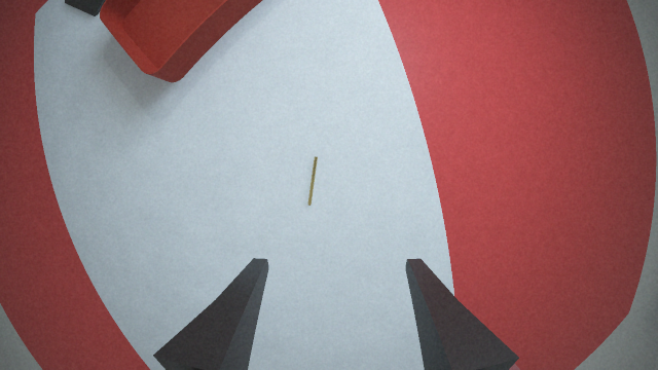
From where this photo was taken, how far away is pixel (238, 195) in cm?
40.7

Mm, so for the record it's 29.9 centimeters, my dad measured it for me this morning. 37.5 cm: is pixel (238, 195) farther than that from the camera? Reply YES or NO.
NO

